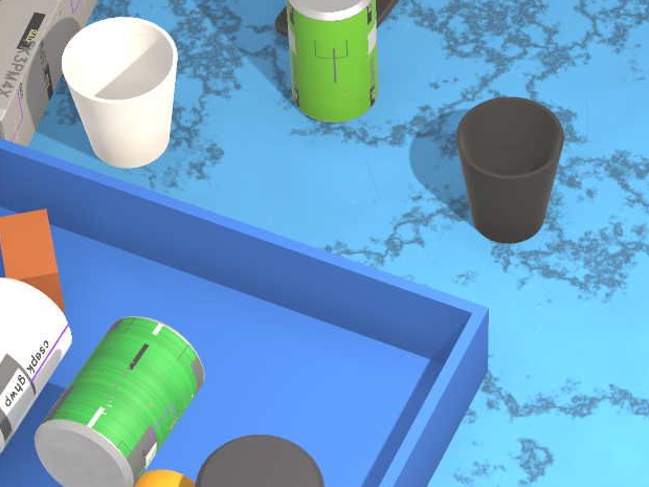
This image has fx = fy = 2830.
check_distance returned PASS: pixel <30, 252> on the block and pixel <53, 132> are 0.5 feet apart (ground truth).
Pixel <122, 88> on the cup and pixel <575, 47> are 1.1 feet apart.
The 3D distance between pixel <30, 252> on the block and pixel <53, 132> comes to 0.5 feet.
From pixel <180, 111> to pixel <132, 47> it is 0.2 feet.
